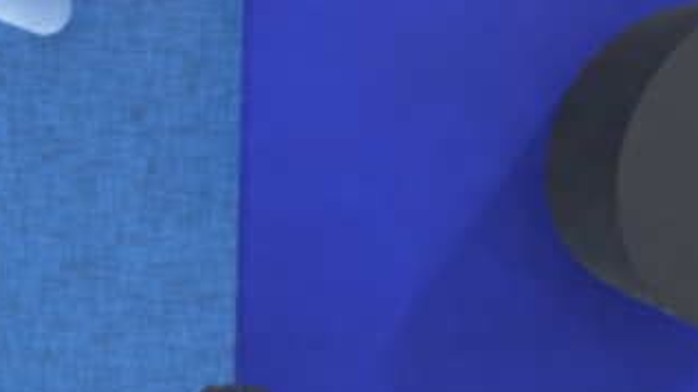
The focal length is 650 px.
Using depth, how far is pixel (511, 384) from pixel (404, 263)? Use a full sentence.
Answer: Between pixel (511, 384) and pixel (404, 263), the distance is 3.8 cm.
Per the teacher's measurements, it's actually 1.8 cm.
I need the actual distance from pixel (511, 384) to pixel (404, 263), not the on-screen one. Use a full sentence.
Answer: The distance from pixel (511, 384) to pixel (404, 263) is 1.8 cm.
